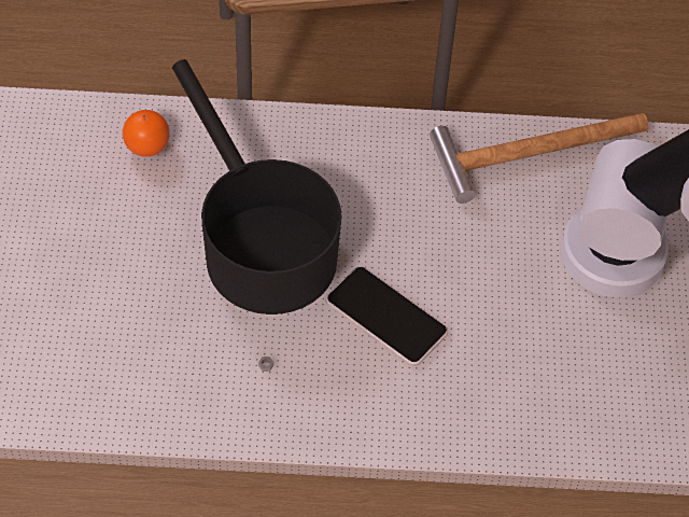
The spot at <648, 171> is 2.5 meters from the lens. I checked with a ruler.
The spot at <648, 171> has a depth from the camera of 2.5 meters.
